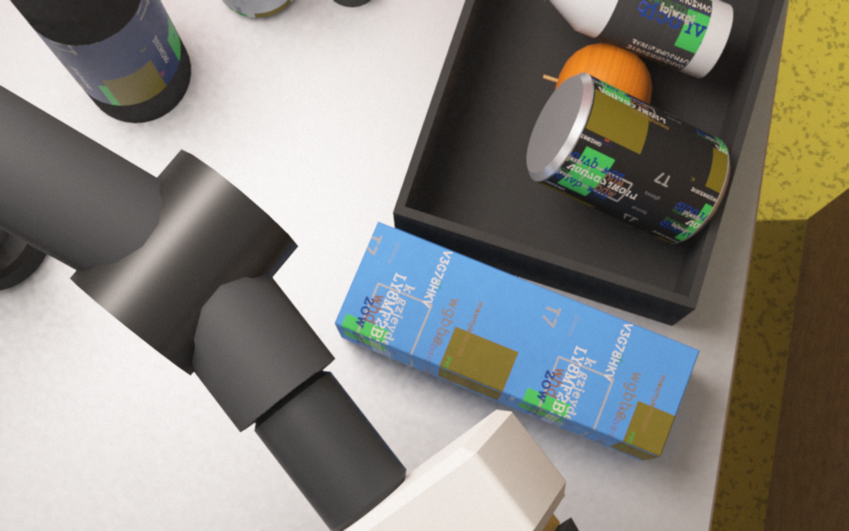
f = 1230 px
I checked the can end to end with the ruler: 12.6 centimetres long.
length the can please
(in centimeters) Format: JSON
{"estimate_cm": 12.6}

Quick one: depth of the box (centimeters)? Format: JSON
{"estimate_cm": 77.4}

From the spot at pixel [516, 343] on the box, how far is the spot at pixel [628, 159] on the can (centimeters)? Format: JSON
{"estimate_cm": 13.4}

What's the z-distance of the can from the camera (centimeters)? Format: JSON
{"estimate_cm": 74.7}

